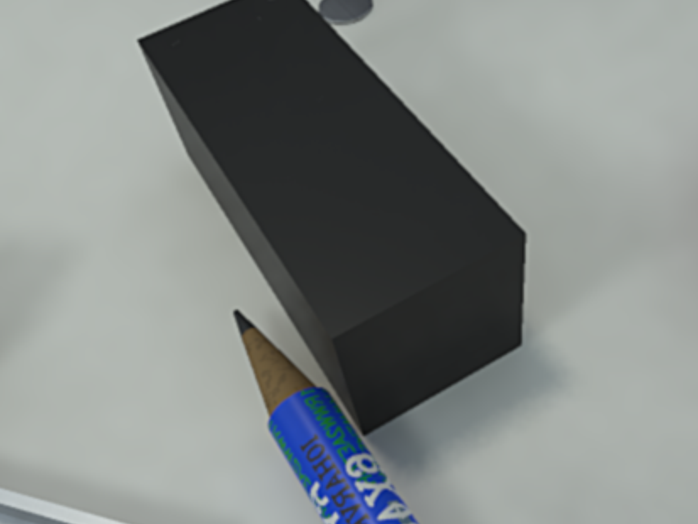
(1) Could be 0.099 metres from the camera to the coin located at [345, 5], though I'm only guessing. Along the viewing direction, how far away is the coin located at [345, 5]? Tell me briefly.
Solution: 0.334 metres, roughly.
